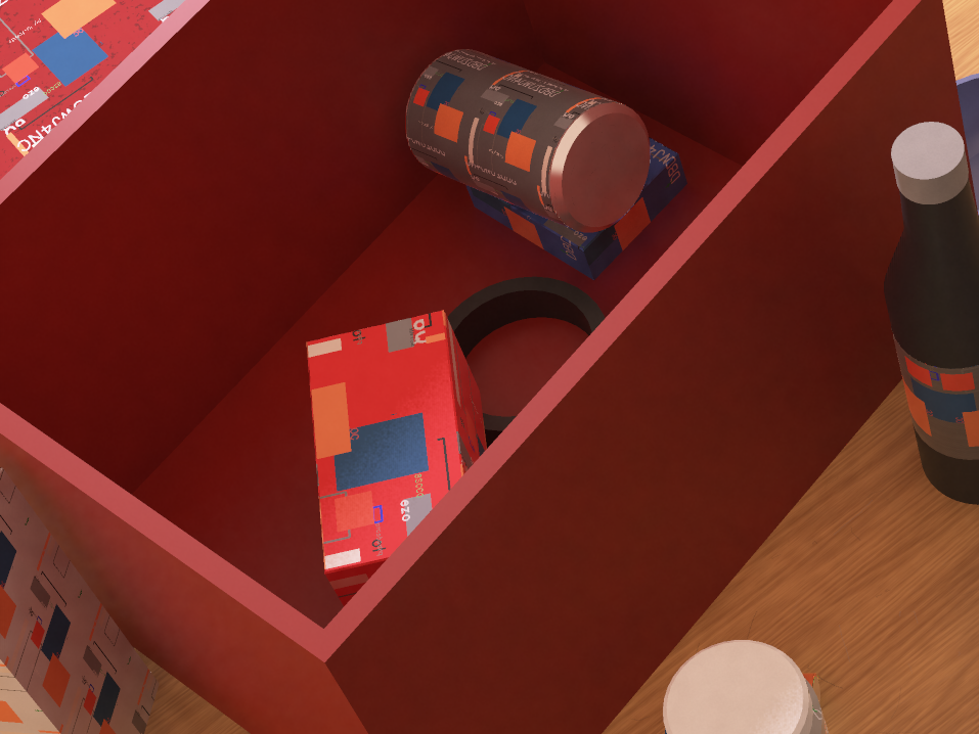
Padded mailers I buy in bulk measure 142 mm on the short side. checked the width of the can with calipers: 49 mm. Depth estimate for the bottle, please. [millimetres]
903
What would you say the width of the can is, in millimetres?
49
